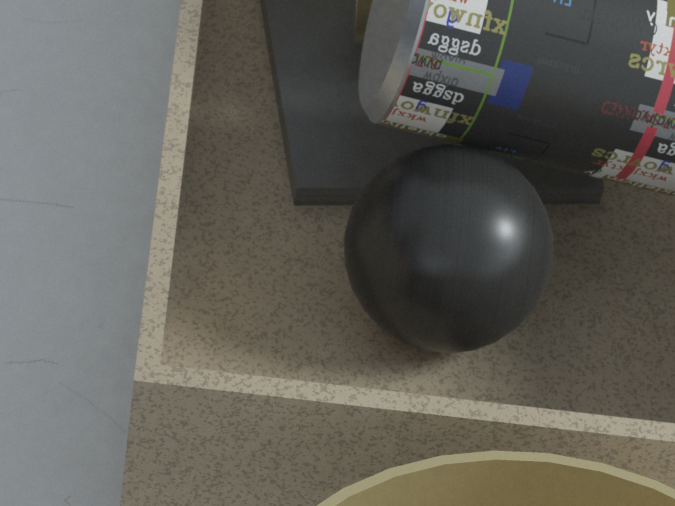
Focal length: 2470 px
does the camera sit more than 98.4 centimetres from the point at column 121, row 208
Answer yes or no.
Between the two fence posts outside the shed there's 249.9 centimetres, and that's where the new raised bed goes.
no
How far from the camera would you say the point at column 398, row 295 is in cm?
76.3 centimetres or so.
